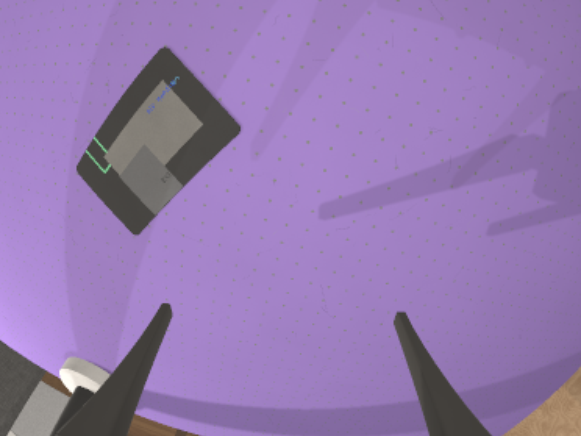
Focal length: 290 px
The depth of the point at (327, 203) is 13.4 centimetres.
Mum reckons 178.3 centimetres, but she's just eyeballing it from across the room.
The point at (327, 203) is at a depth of 13.4 centimetres.
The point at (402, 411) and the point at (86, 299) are 28.4 centimetres apart.
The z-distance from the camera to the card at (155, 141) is 12.4 centimetres.
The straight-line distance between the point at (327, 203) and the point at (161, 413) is 29.4 centimetres.
